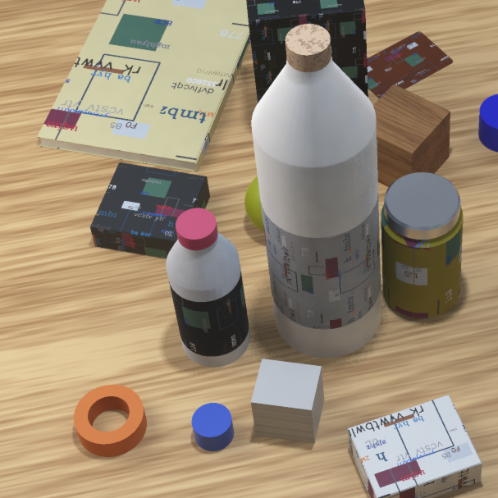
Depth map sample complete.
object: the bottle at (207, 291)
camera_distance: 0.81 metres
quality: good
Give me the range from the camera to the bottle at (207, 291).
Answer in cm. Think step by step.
Distance from the camera = 81.0 cm, as given
There's nothing to calculate: the depth is 81.0 cm.
